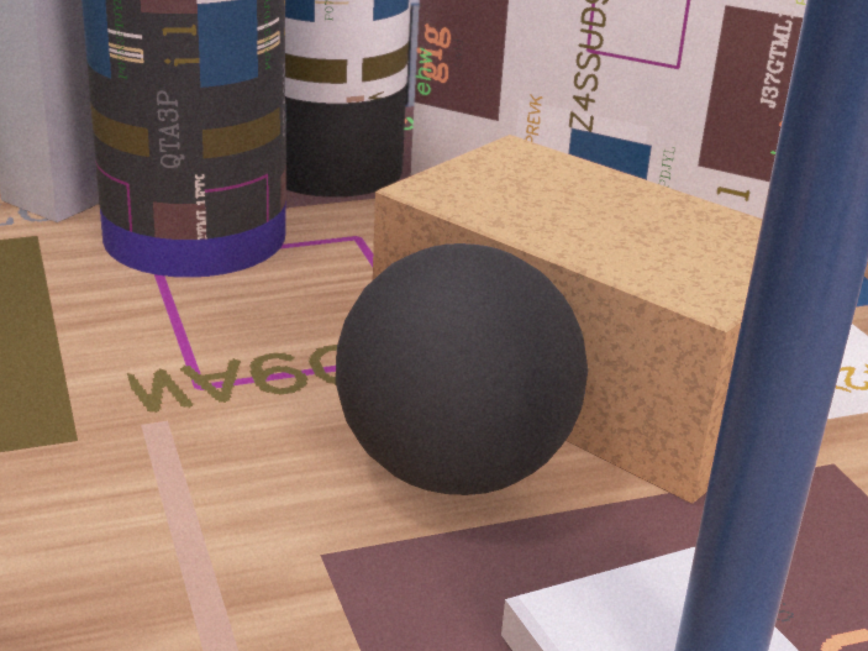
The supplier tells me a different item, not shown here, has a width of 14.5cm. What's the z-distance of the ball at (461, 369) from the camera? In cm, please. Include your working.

Actual size ≈ 6.3 cm
Edges: (336, 369), (587, 369)
Apparent size = 587 - 336 = 251 px
Focal length ≈ 1270 px
Distance = focal length · actual size / apparent size = 1270 · 6.3 / 251 = 31.9 cm
